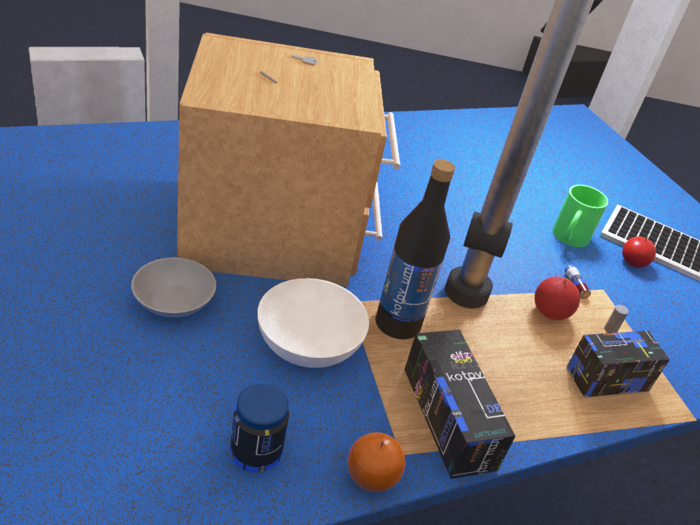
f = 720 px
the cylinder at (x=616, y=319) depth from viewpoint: 120.5 cm.
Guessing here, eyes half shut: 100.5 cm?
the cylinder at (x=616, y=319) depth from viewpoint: 120.5 cm.
